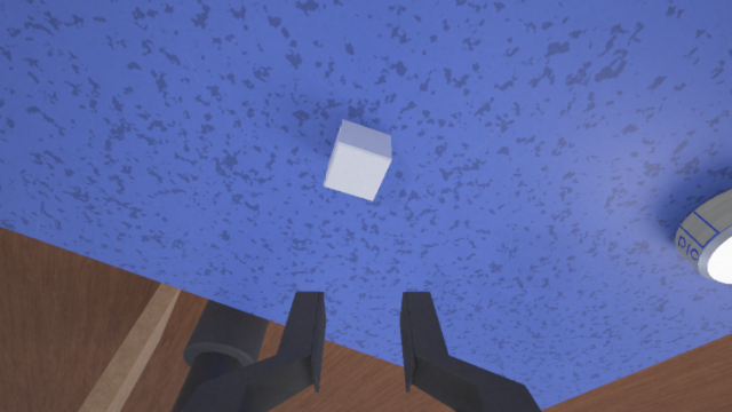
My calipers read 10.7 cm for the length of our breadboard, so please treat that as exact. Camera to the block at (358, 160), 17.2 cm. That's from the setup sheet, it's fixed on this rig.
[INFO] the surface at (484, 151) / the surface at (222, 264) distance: 21.6 cm.
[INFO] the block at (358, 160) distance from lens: 17.2 cm.
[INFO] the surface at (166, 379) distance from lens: 155.3 cm.
